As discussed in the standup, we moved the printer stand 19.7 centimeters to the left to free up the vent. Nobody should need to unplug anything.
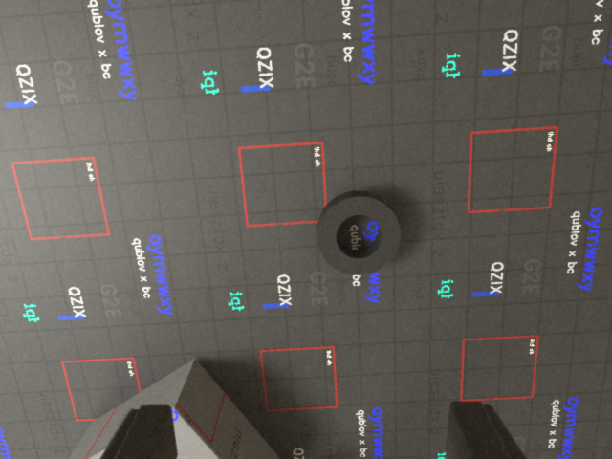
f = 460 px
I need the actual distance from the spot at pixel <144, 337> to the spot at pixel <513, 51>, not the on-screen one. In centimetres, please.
33.9 centimeters
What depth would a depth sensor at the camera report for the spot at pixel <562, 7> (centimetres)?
29.5 centimeters
